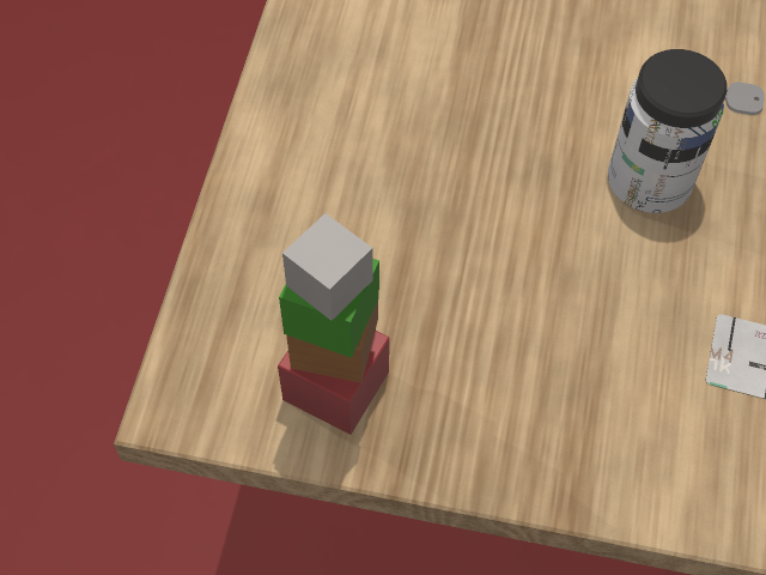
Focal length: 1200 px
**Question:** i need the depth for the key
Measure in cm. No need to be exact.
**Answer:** Looks like 89 cm.

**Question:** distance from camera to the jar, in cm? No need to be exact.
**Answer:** Approximately 76 cm.

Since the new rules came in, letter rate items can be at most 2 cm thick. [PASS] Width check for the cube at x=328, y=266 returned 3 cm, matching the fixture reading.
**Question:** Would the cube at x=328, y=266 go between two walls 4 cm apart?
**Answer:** Yes

